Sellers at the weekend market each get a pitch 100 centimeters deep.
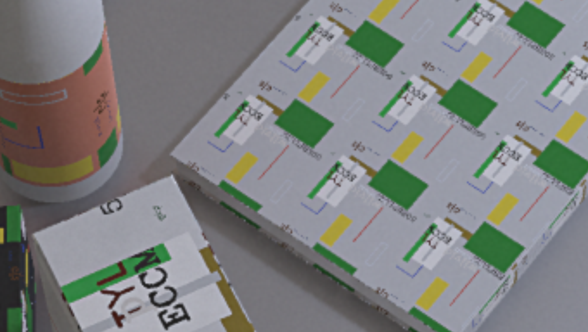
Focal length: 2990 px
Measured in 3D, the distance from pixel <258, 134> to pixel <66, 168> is 9 centimeters.
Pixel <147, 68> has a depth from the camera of 145 centimeters.
